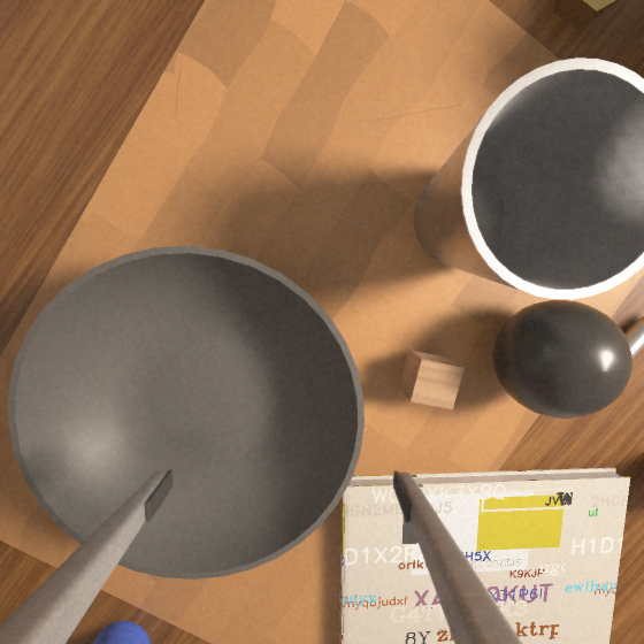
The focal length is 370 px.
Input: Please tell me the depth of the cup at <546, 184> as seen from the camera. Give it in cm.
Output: 16.5 centimetres
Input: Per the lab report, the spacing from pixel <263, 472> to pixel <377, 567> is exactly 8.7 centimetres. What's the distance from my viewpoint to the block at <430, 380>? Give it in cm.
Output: 18.7 centimetres
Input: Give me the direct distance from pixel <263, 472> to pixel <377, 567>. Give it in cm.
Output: 8.7 centimetres
